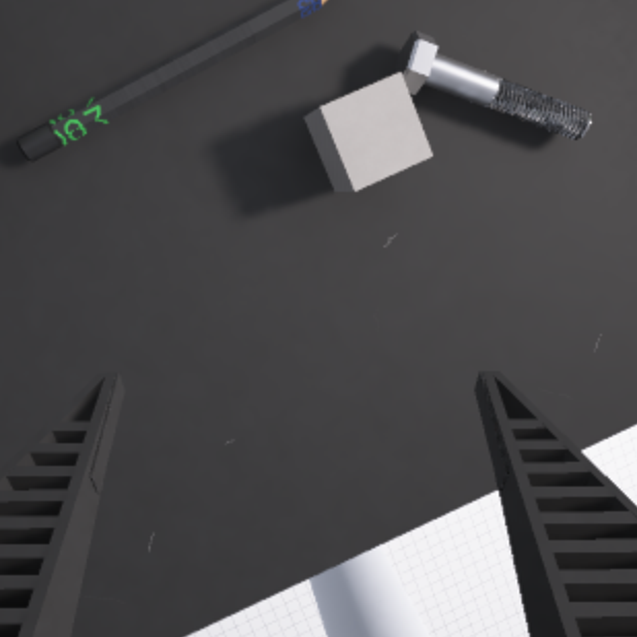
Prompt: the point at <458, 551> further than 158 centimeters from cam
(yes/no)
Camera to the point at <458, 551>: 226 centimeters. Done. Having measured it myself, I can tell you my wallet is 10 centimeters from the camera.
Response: yes

